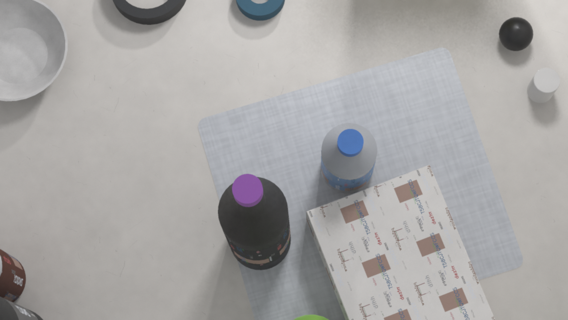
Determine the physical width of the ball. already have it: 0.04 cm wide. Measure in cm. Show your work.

0.04 cm can't be right, so I'll go by the picture.
Distance from the camera ~ 144.5 cm
Edges: (500, 41), (531, 26)
Size in pixels = sqrt((531 - 500)**2 + (41 - 26)**2) = 34 px
Focal length ~ 1150 px
Physical size = distance from the camera * size in pixels / focal length = 144.5 * 34 / 1150 = 4.3 cm
